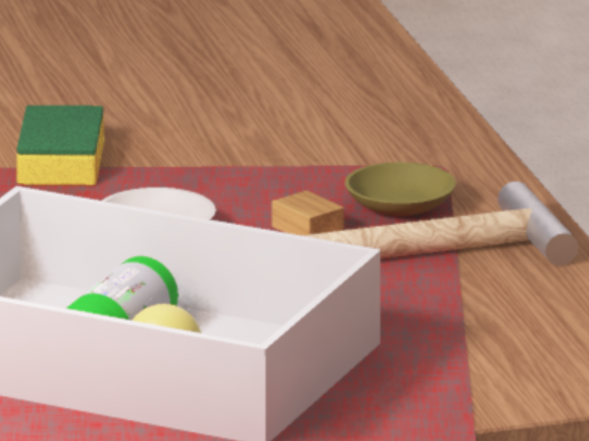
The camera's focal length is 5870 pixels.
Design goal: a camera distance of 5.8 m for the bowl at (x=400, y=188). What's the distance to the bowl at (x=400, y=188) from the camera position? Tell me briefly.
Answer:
I'd estimate 4.6 m.
